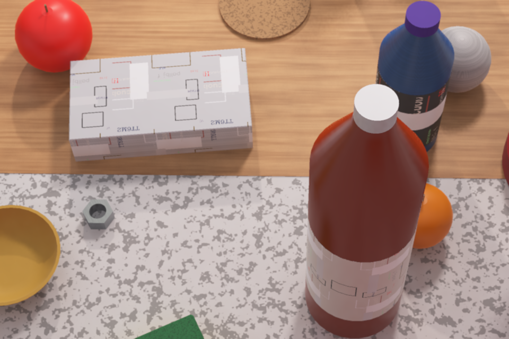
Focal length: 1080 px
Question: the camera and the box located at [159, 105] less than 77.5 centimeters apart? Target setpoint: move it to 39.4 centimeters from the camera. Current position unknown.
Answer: No

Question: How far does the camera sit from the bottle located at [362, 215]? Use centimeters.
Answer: 77.9 centimeters

